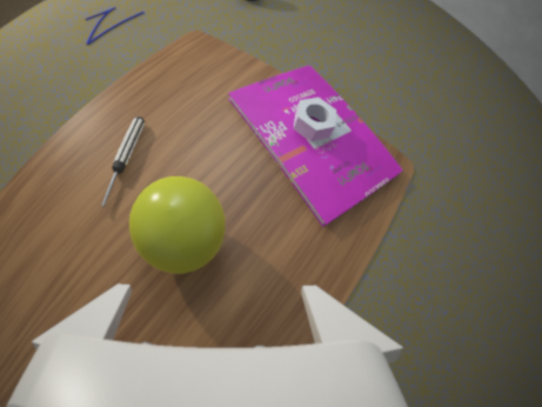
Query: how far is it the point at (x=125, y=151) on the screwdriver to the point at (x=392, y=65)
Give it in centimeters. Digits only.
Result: 39.2
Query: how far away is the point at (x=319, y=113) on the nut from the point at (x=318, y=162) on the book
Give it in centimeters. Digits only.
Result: 5.7
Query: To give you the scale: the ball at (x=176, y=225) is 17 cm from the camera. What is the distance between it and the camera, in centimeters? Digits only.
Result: 17
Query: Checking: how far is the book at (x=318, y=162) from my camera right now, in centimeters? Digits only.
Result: 27.6
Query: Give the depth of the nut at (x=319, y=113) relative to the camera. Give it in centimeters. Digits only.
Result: 29.1
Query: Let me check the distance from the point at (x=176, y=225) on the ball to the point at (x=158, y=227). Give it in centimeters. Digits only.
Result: 1.2
